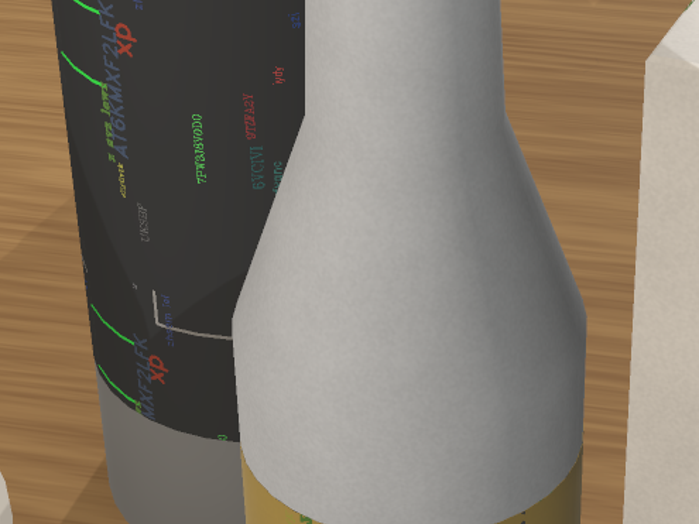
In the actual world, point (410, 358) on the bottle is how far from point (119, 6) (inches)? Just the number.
5.4
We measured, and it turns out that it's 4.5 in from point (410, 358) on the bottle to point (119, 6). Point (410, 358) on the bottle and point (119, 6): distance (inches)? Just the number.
4.5
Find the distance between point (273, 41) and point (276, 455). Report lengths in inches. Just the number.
3.7
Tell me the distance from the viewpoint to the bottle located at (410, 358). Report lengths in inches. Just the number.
11.4
